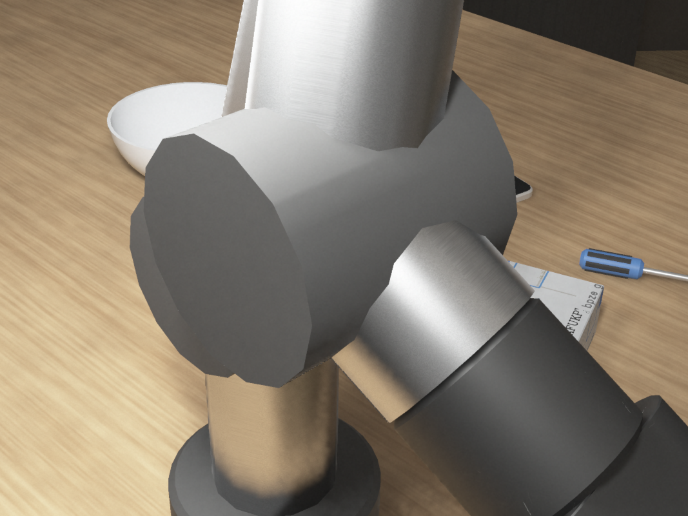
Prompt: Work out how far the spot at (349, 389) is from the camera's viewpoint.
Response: 717 mm

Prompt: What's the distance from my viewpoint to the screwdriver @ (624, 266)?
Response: 822 mm

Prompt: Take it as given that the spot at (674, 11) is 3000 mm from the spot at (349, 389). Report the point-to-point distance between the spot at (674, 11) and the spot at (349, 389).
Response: 3000 mm

